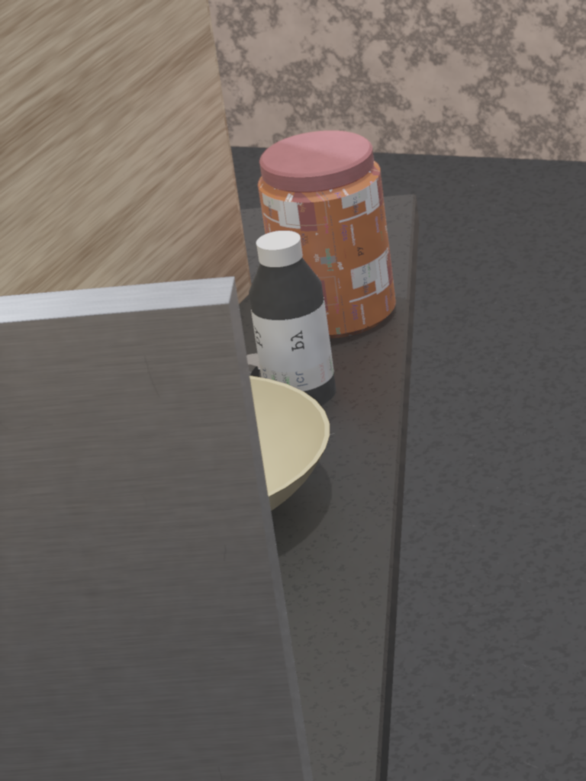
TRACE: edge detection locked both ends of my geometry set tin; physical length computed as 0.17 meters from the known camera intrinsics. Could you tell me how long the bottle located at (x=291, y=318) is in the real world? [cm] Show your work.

Depth ≈ 156.6 cm
Edge pixels: (277, 231), (299, 389)
Size in the image = √((299 − 277)² + (389 − 231)²) = 160 px
Focal length ≈ 2280 px
True size = depth × size in the image ÷ focal length = 156.6 × 160 ÷ 2280 = 11.0 cm
